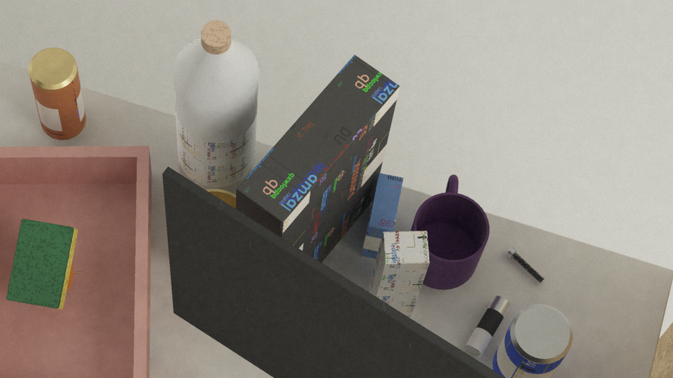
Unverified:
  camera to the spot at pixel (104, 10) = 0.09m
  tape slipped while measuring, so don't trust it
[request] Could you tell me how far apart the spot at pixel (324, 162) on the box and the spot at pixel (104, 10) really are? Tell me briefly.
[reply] ~1.22m
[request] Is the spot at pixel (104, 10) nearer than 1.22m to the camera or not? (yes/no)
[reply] no
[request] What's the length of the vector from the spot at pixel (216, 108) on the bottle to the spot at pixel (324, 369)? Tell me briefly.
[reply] Somewhere around 0.3m.
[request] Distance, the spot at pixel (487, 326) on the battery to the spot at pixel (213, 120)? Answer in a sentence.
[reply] They're about 0.39m apart.
